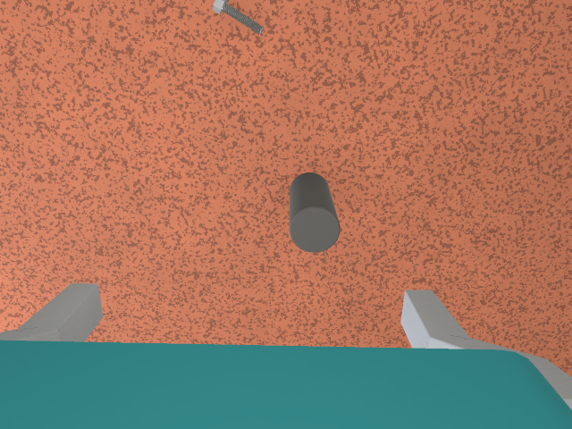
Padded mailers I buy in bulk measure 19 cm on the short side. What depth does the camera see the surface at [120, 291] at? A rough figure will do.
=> 35 cm
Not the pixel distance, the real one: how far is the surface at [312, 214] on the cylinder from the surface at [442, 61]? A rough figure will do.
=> 14 cm
